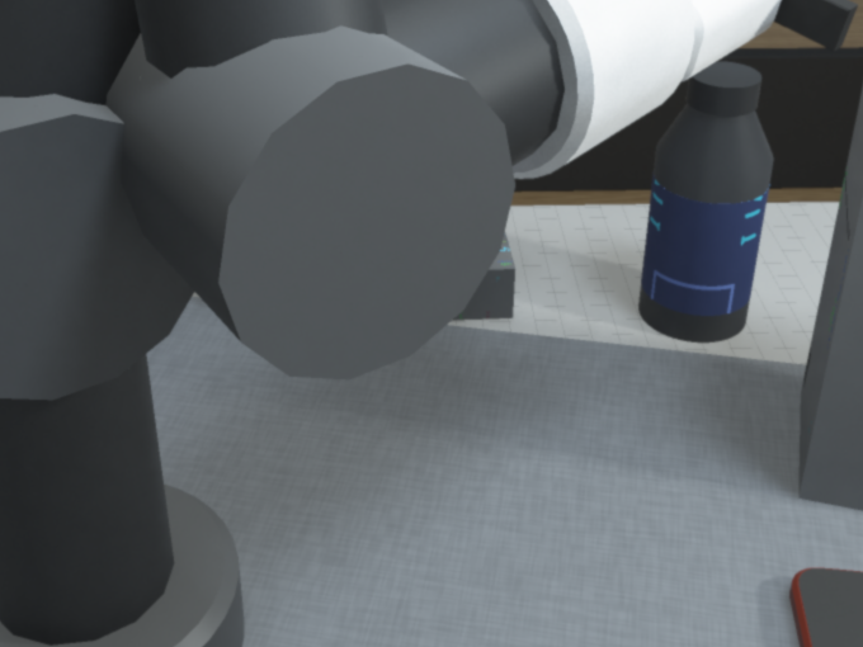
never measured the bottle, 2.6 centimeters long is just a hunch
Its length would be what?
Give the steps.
Depth ≈ 52.3 cm
Opposite edges: (685, 340), (729, 63)
Apparent span = √((729 - 685)² + (340 - 63)²) = 280 px
Focal length ≈ 1180 px
True span = depth · apparent span / focal length = 52.3 · 280 / 1180 = 12.4 cm
